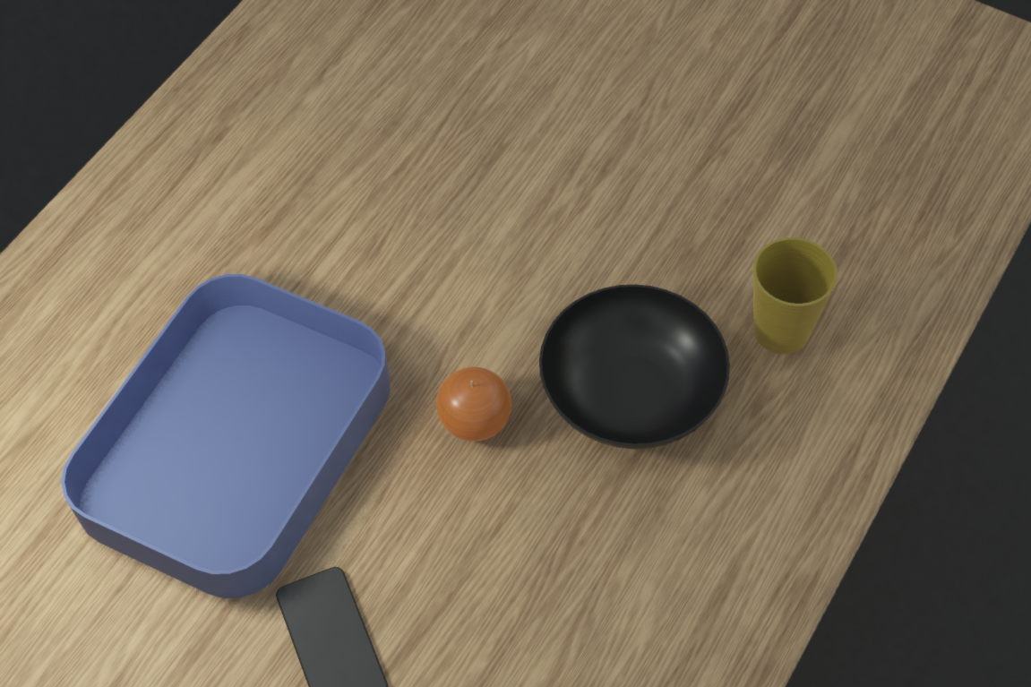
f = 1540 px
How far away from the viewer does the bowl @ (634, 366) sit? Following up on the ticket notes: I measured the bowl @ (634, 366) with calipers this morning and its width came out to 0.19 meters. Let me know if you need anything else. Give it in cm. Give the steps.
Real size ≈ 19.0 cm, as given
Edges: (539, 366), (729, 366)
Apparent size = 729 − 539 = 190 px
Distance = focal length × real size / apparent size = 1540 × 19.0 / 190 = 154.0 cm
